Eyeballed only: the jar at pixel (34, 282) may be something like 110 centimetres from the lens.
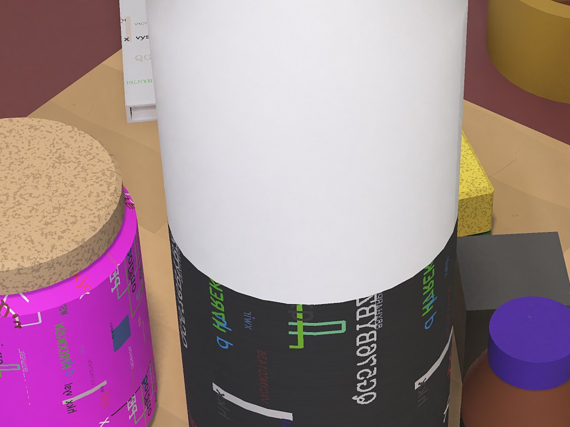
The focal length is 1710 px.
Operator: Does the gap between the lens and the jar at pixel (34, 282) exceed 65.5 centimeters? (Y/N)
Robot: N
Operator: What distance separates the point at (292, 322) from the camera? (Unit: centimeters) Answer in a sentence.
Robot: Relative to the camera, the point at (292, 322) sits at a depth of 48.9 centimeters.
